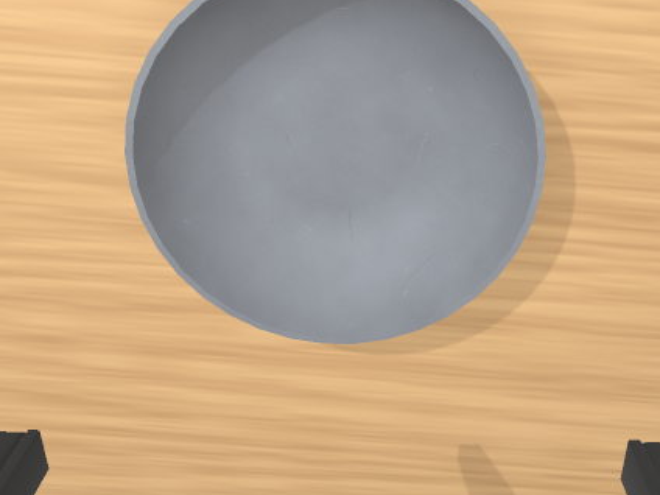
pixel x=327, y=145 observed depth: 0.304m
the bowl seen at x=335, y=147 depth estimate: 0.304m
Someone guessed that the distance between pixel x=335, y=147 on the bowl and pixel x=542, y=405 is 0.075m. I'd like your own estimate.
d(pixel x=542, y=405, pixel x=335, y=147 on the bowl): 0.176m
